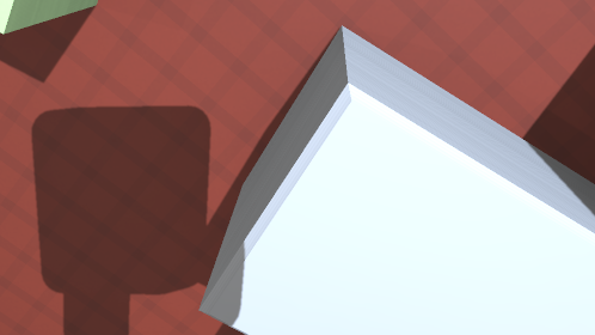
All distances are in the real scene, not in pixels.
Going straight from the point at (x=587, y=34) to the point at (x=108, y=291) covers 132 millimeters.
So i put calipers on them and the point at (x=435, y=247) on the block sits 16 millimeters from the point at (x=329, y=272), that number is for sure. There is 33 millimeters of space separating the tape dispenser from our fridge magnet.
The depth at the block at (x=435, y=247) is 80 millimeters.
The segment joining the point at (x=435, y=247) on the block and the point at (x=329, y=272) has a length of 16 millimeters.
